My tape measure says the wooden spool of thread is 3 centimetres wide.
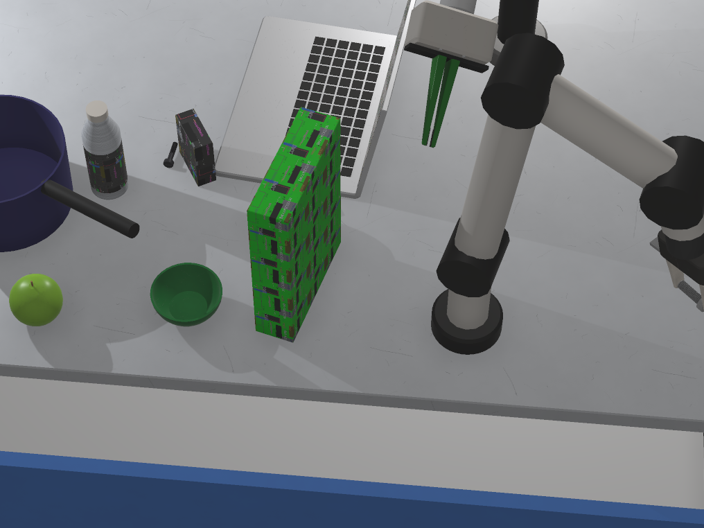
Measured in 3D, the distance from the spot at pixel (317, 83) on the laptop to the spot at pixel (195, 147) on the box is 26 centimetres.
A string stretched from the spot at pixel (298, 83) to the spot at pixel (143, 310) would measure 46 centimetres.
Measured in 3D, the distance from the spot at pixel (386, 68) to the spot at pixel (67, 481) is 86 centimetres.
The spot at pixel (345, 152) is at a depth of 258 centimetres.
